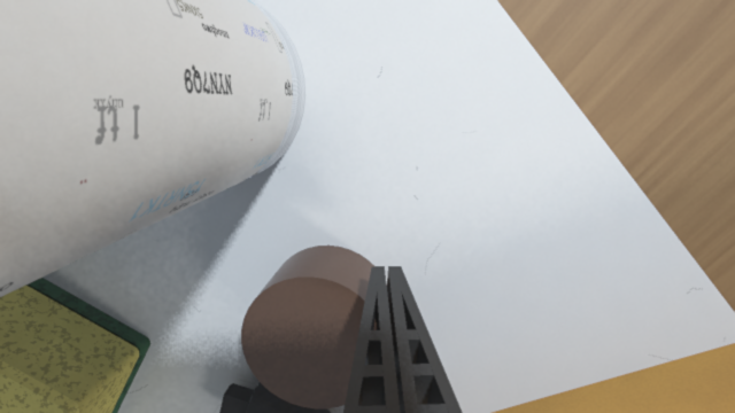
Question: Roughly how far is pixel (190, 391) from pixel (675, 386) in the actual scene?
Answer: The distance is about 171 millimeters.

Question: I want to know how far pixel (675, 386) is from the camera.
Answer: That's 133 millimeters.

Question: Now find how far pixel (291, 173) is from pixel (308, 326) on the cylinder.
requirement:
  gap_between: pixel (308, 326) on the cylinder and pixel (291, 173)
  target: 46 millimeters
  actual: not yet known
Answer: The distance is about 50 millimeters.

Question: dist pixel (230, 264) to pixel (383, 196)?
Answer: ~60 millimeters

